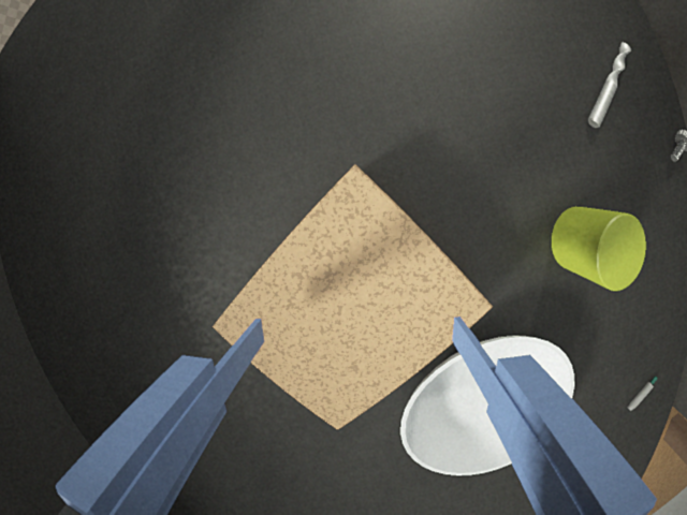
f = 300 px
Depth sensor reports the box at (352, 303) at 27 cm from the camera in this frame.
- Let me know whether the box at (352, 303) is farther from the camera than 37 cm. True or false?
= False
